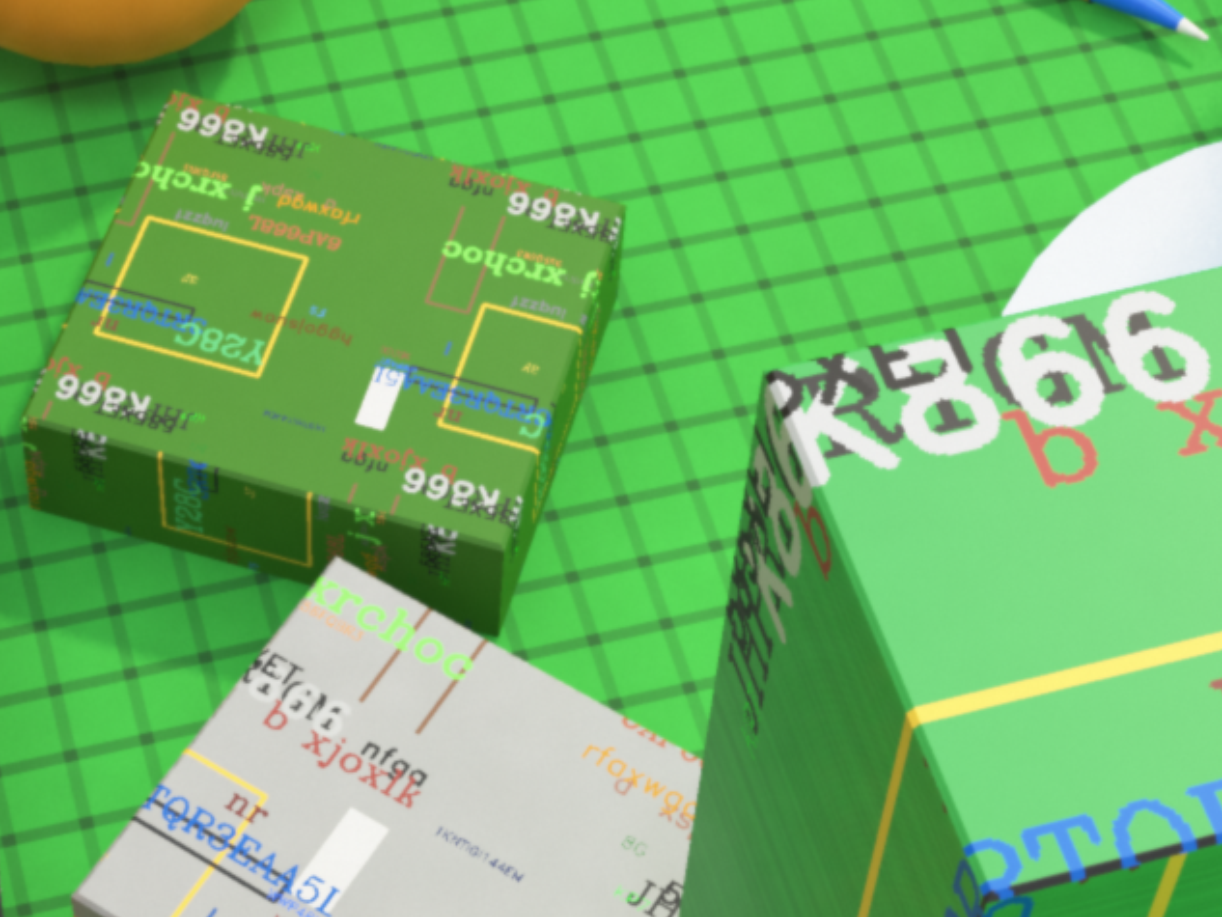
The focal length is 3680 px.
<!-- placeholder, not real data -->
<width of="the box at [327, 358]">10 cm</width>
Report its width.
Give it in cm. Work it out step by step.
Depth ≈ 63.8 cm
Opposite edges: (82, 288), (571, 424)
Apparent size = √((571 - 82)² + (424 - 288)²) = 508 px
Real size = depth · apparent size / focal length = 63.8 · 508 / 3680 = 8.8 cm
